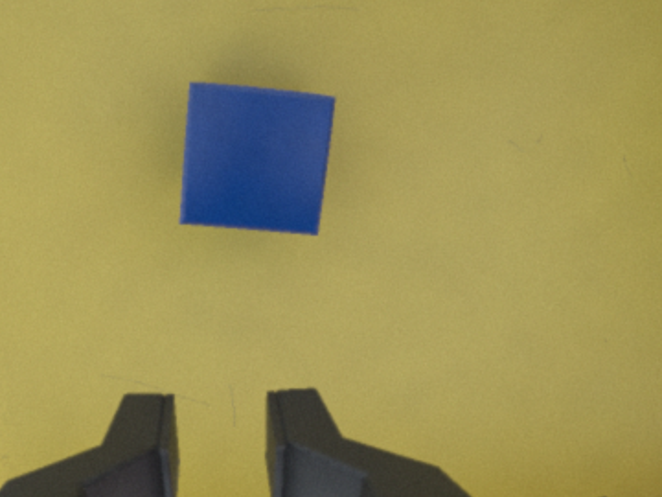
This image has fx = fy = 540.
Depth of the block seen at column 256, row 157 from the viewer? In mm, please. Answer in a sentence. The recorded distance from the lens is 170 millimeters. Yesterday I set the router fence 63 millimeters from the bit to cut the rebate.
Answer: You said it's 170 millimeters.
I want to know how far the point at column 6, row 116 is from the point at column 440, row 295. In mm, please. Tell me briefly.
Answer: 207 millimeters
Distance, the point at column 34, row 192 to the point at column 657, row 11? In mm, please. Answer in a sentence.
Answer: I get 310 millimeters.
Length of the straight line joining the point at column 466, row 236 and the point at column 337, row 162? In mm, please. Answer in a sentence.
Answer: I get 69 millimeters.
